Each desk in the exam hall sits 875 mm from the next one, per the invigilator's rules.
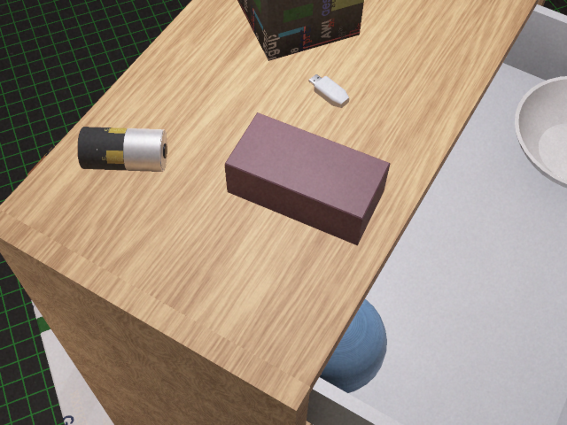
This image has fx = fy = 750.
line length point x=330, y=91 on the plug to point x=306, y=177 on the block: 88 mm
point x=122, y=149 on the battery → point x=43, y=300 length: 134 mm
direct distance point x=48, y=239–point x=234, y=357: 133 mm
